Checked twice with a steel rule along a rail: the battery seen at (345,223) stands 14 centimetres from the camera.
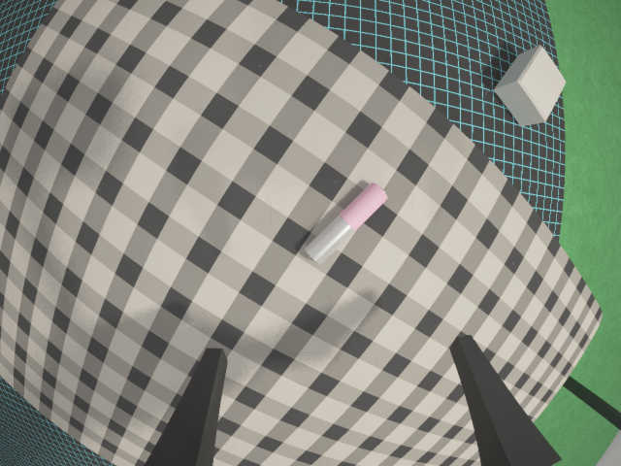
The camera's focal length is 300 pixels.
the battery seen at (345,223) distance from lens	14 centimetres
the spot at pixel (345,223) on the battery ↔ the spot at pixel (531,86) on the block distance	13.8 centimetres
